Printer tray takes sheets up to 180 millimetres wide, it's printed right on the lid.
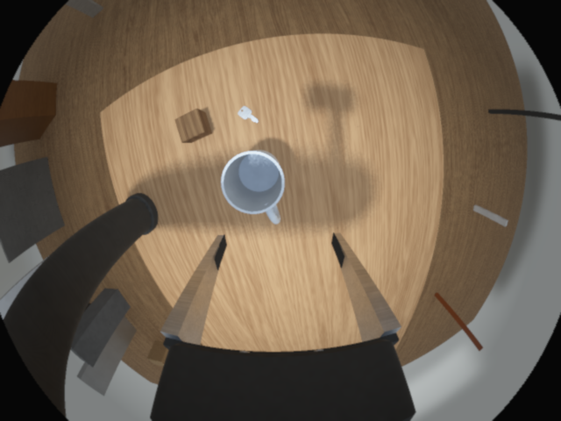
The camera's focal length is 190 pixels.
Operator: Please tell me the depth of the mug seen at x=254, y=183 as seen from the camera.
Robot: 314 millimetres
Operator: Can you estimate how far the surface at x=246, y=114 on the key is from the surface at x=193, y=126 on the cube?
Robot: 90 millimetres
